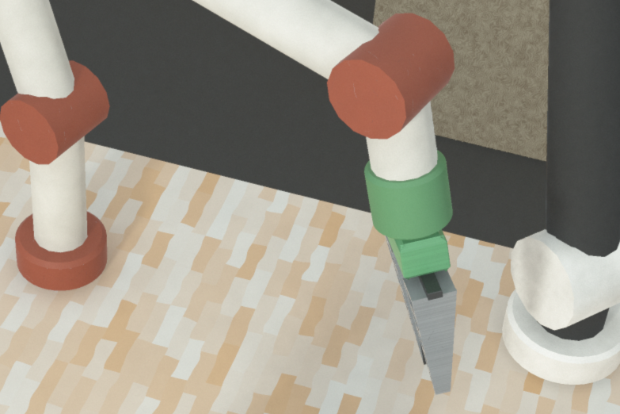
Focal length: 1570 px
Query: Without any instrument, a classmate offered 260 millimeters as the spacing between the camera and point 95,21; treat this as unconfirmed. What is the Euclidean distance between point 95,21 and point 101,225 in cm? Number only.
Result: 186.9
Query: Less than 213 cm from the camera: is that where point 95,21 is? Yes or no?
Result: no
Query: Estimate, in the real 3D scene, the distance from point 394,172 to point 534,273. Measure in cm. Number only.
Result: 26.6
